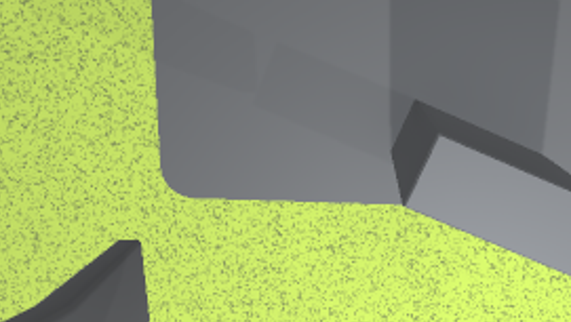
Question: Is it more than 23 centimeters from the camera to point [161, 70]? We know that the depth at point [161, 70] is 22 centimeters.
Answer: nope

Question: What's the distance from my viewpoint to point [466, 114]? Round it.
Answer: Depth: 20 centimeters.

